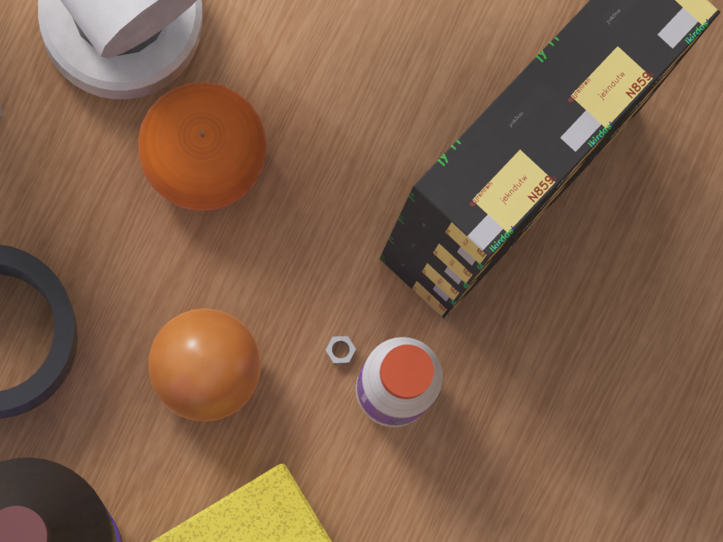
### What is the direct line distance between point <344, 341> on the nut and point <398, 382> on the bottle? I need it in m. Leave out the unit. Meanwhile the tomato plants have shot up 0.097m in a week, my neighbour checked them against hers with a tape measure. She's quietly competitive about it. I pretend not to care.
0.11

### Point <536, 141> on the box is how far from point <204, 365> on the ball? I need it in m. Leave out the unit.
0.28

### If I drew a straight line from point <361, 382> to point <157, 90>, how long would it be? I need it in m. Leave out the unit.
0.23

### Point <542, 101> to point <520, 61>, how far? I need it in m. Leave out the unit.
0.28

